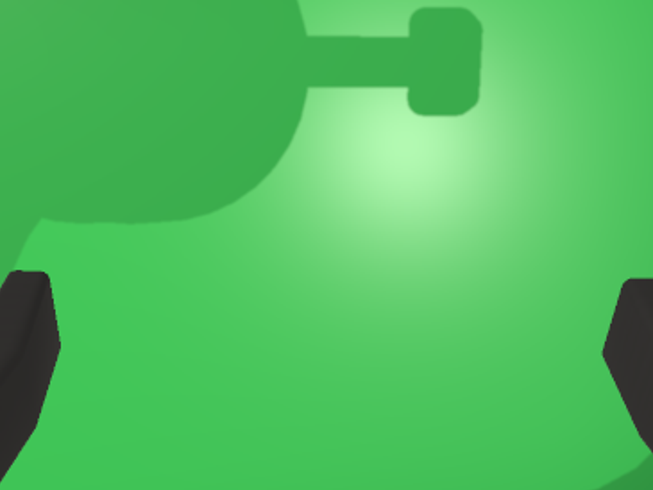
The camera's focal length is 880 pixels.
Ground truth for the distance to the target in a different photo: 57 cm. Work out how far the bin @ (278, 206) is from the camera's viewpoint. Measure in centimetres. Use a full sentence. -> The camera sees the bin @ (278, 206) at a depth of 22 cm.
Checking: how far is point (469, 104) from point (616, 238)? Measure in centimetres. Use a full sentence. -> A straight line from point (469, 104) to point (616, 238) would be 5 cm long.
